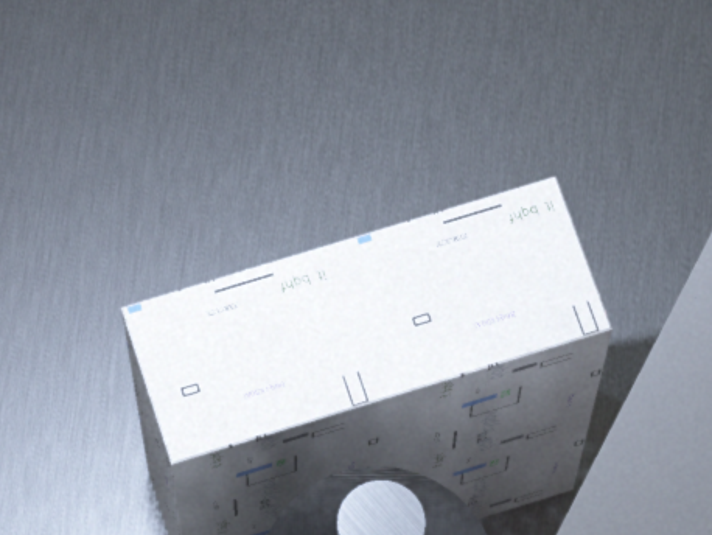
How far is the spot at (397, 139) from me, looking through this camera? 156 cm
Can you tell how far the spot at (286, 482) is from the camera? 135 cm
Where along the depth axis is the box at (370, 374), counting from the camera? 129 cm
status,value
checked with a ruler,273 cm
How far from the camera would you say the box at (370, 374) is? 273 cm
